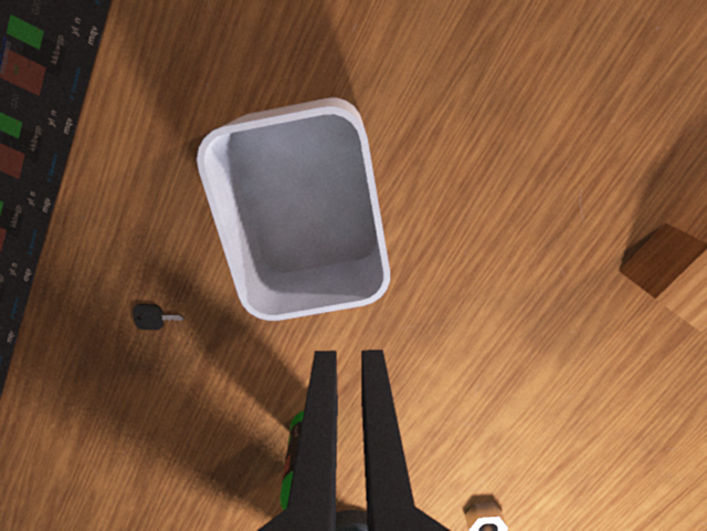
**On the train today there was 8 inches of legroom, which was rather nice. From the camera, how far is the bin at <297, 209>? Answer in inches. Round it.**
Roughly 16 inches from the viewpoint.

